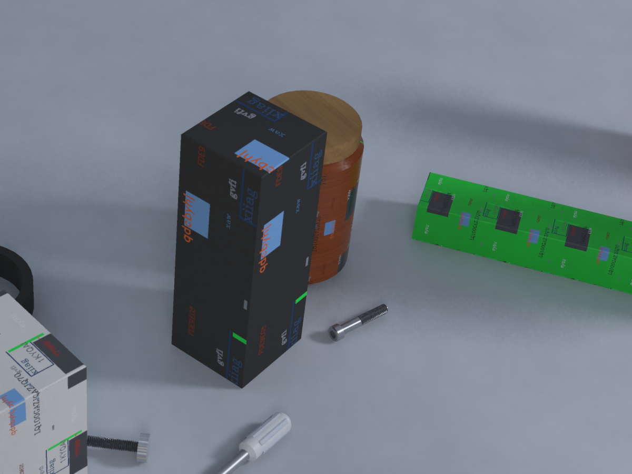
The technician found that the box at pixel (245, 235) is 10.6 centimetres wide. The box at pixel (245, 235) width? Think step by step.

Real size ≈ 10.6 cm (your figure)
Answer: 10.6 cm
